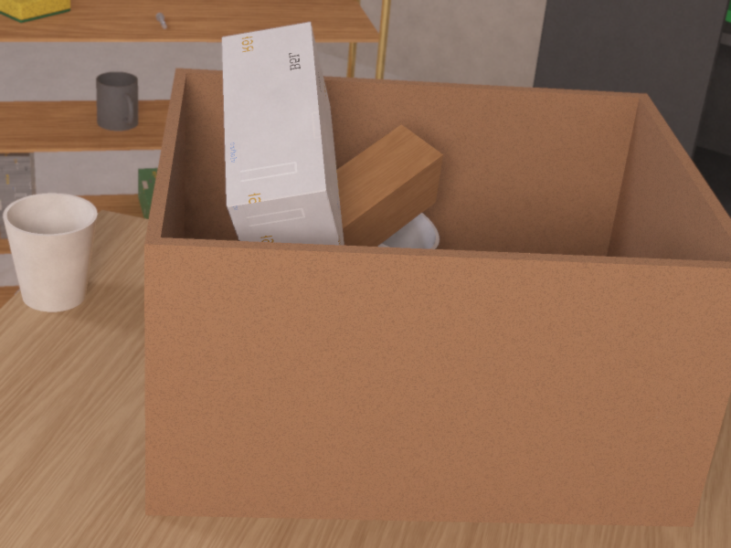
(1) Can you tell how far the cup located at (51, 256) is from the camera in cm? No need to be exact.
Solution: 108
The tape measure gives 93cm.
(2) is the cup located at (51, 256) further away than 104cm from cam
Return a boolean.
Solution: false
